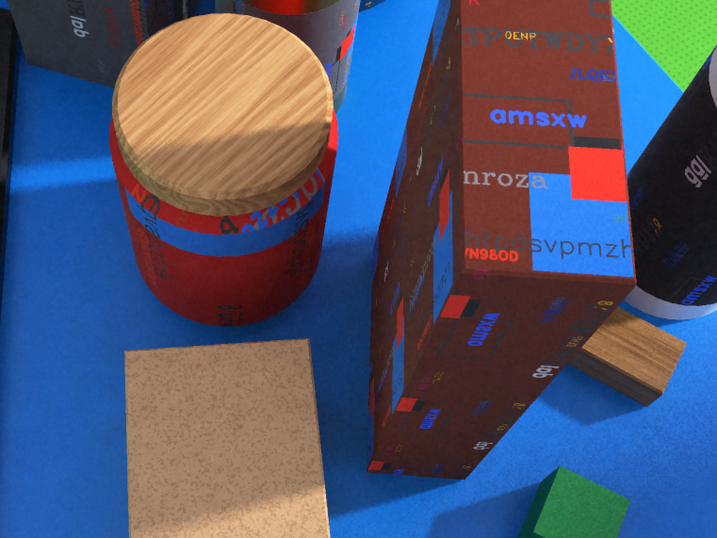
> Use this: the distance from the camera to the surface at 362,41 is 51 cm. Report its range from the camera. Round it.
51 cm.
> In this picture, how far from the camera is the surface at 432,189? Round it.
29 cm.
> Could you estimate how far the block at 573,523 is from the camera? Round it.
39 cm.
